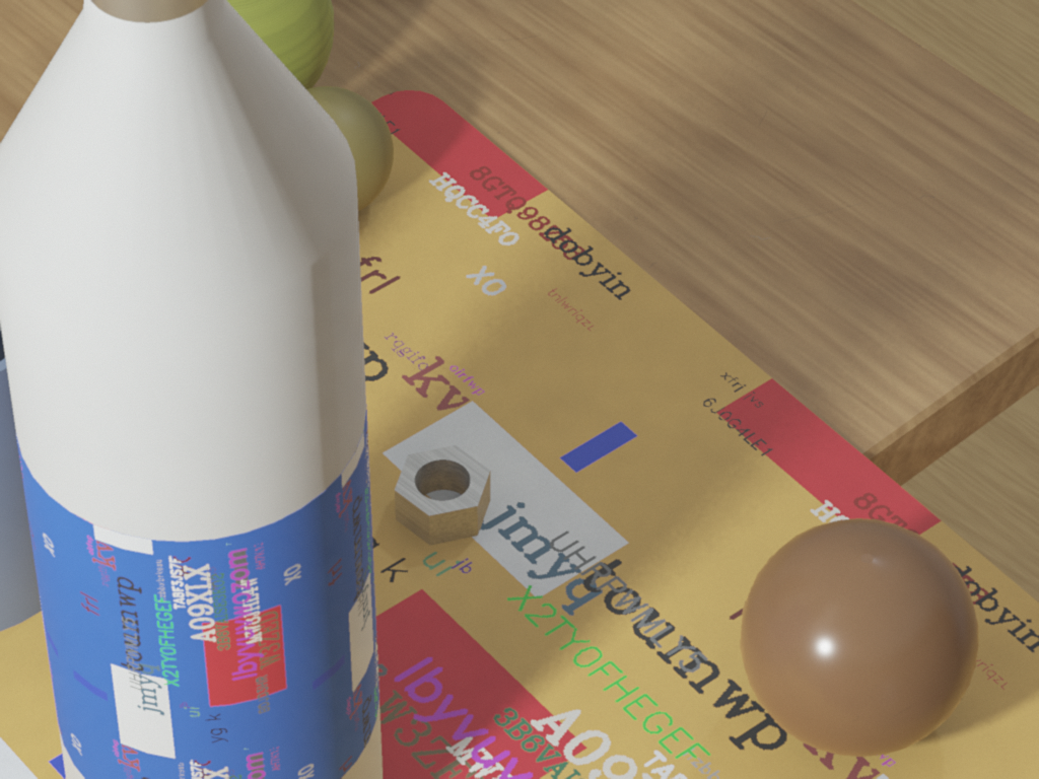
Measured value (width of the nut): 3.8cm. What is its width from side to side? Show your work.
True size ≈ 3.8 cm (given)
So the width is 3.8 cm.
